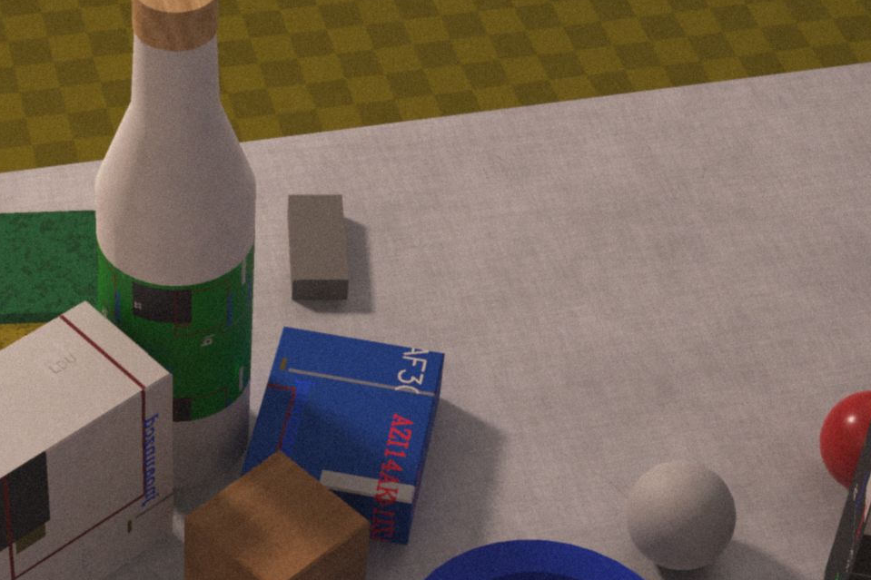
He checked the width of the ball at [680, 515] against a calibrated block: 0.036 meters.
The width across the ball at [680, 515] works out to 0.036 meters.
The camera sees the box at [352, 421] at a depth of 0.813 meters.
